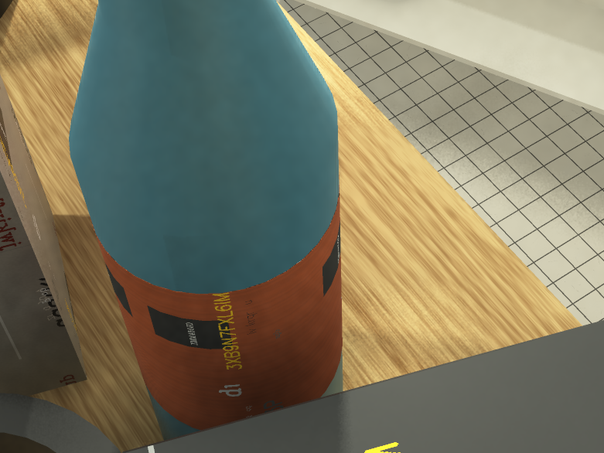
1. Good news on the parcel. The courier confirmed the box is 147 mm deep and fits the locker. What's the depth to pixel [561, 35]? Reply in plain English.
Pixel [561, 35] sits 1631 mm from the camera.
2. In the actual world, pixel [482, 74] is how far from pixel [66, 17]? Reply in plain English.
The vector from pixel [482, 74] to pixel [66, 17] has a length of 1198 mm.
